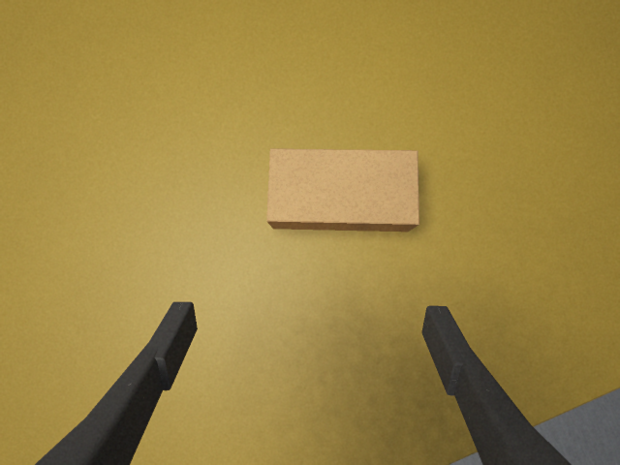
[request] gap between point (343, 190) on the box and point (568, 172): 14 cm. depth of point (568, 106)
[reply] 21.6 cm.
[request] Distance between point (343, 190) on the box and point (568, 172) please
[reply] 14 cm.
